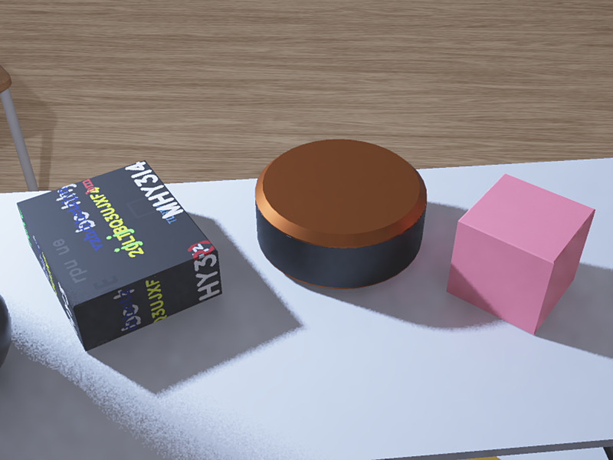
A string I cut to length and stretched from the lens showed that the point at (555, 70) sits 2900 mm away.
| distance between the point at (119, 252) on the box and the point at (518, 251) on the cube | 175 mm |
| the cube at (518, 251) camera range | 321 mm |
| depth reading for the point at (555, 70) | 2900 mm |
